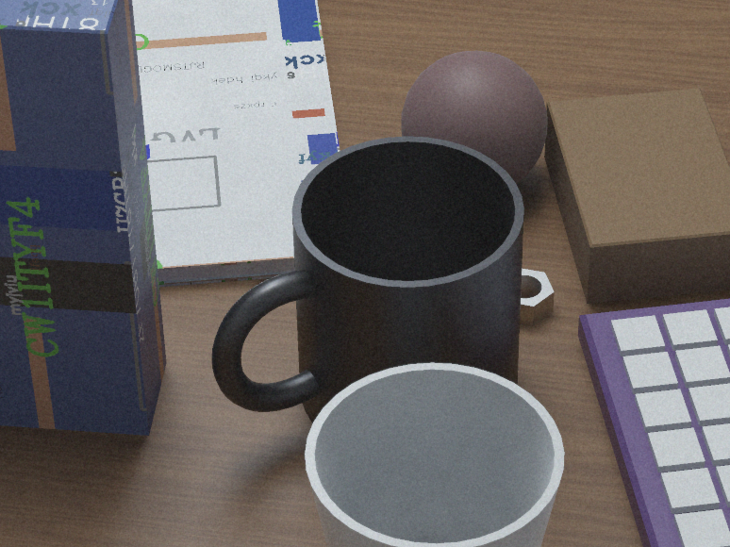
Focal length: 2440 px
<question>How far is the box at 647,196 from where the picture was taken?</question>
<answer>910 mm</answer>
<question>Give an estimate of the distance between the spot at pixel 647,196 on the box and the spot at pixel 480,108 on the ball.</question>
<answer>70 mm</answer>
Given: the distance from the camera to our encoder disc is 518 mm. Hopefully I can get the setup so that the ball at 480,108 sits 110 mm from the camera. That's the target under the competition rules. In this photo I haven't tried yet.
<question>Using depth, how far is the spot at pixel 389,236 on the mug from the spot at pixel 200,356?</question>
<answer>83 mm</answer>
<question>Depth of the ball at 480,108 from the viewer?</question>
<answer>917 mm</answer>
